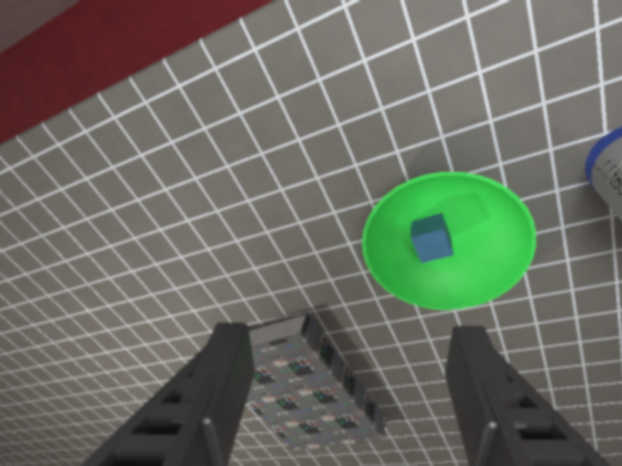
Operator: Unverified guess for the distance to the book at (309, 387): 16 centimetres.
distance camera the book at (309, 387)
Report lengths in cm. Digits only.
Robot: 47.4
